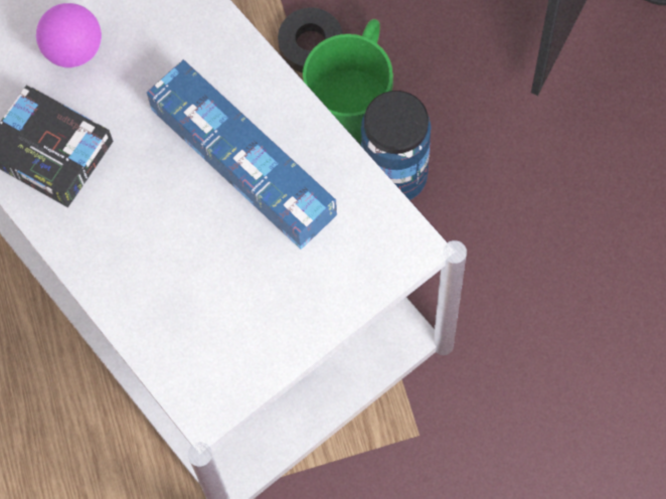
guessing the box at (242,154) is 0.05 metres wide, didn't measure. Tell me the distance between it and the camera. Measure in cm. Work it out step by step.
Real span ≈ 5.1 cm
Endpoints: (221, 175), (262, 132)
Apparent span = √((262 − 221)² + (175 − 132)²) = 59 px
Focal length ≈ 1810 px
Distance = focal length × real span / apparent span = 1810 × 5.1 / 59 = 156.5 cm
